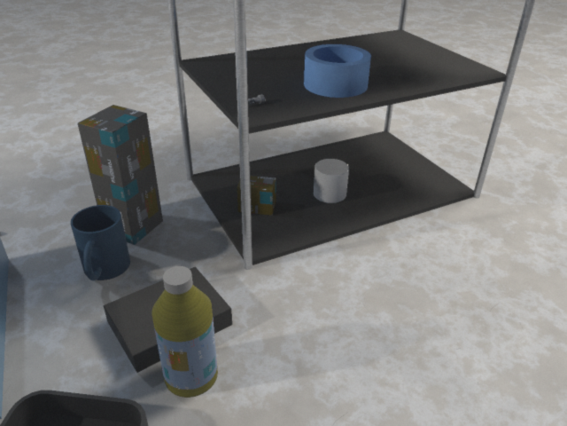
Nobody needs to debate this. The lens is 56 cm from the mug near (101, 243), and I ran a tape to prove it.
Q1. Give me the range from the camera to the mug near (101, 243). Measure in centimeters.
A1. 56

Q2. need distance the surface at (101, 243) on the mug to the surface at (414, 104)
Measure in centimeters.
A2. 69.3

